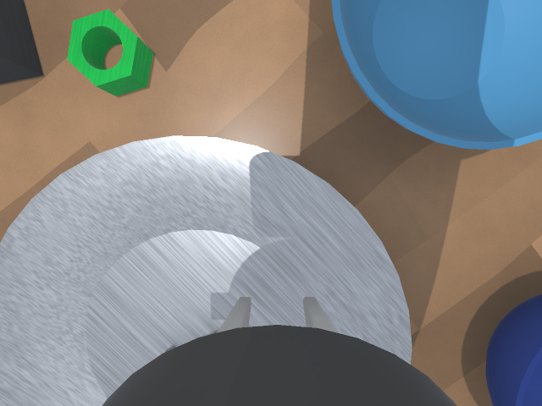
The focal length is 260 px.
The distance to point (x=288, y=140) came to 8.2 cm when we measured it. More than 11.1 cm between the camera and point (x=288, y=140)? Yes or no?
no
